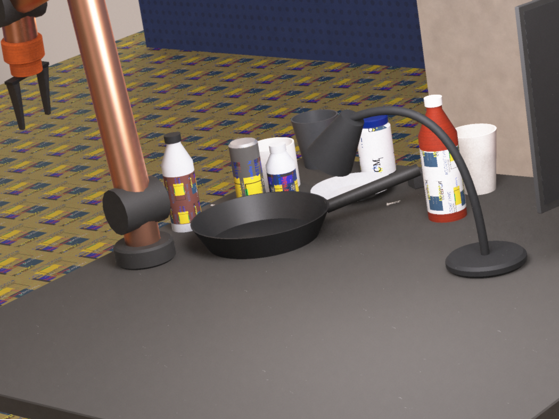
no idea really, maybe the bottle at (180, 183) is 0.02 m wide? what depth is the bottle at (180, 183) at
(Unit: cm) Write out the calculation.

Real size: about 5.5 cm
Endpoints: (164, 184), (195, 179)
Size in the image = sqrt((195 - 164)^2 + (184 - 179)^2) = 31 px
Focal length: about 1800 px
Distance from the camera = focal length * real size / size in the image = 1800 * 5.5 / 31 = 319.4 cm
